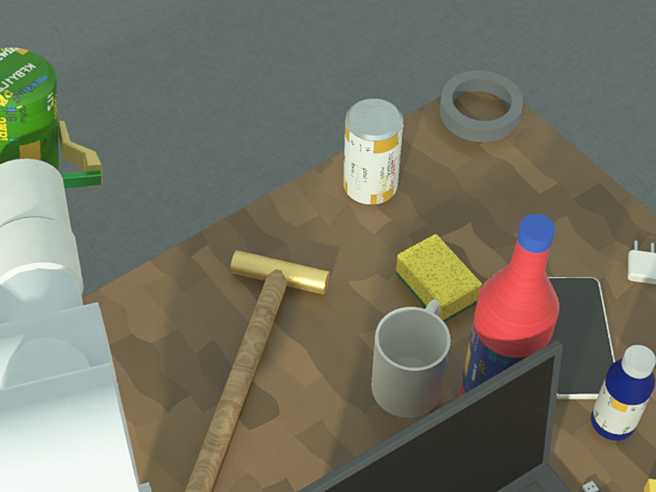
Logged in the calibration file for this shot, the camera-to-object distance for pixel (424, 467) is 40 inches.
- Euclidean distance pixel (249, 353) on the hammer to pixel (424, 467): 11 inches
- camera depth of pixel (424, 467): 40 inches
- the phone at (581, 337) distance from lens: 49 inches
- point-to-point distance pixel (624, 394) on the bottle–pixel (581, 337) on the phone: 6 inches
